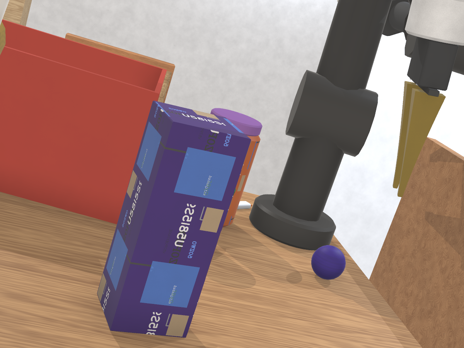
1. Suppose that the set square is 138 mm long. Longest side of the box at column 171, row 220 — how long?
208 mm.
